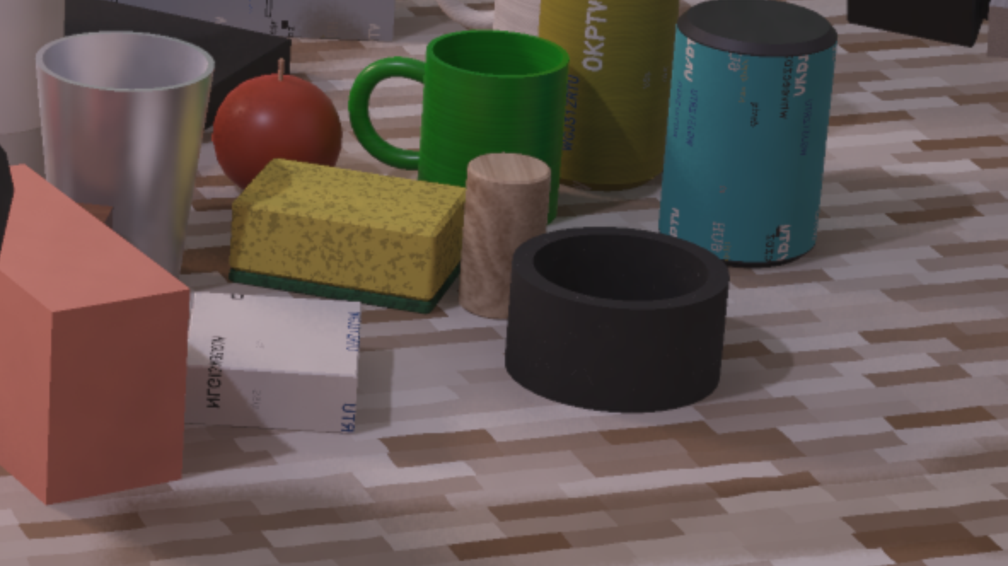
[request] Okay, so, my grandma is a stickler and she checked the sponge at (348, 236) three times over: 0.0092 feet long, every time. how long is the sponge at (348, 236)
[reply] Roughly 0.3 feet. The 0.0092 feet figure must have the wrong number or unit.
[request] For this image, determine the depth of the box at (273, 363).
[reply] Estimated at 5.7 feet.
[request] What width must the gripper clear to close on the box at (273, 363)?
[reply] I'd say 0.2 feet.
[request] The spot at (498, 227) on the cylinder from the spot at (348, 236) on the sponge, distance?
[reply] approx 0.2 feet
